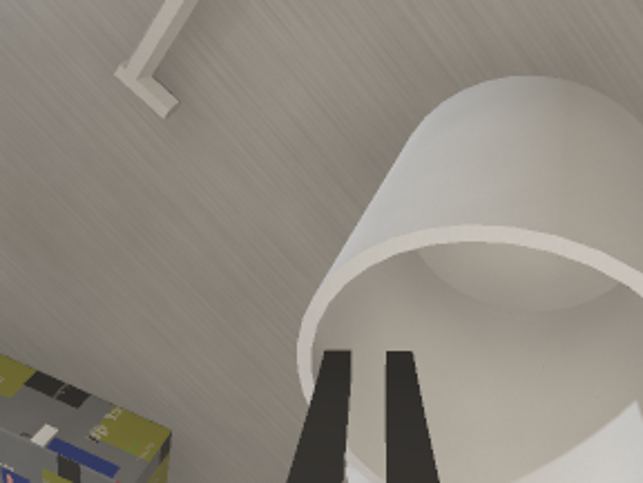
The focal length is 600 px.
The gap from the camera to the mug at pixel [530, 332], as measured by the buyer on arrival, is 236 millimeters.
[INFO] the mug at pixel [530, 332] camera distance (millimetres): 236
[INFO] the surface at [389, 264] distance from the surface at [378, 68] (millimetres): 74
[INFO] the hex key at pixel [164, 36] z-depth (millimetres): 236
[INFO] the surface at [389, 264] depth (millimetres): 225
